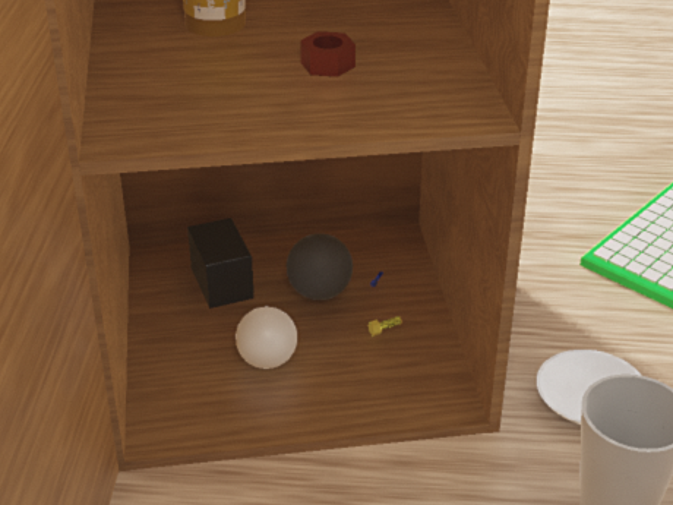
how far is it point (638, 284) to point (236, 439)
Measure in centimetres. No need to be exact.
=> 45
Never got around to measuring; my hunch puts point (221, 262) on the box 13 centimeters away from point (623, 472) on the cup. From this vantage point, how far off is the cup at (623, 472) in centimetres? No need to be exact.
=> 84
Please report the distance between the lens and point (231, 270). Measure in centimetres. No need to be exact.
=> 110
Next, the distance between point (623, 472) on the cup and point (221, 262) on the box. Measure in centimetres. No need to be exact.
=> 44
